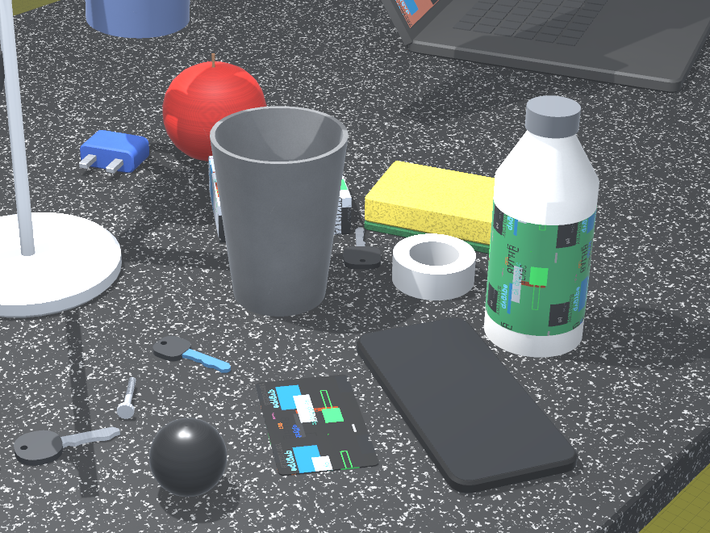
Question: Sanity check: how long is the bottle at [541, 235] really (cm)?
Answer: About 15.5 cm

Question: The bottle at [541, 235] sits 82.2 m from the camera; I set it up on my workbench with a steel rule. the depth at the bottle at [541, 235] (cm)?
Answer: That 82.2 m doesn't fit this picture. I'd estimate 82.2 cm.

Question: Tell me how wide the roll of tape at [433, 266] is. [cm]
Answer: About 5.2 cm

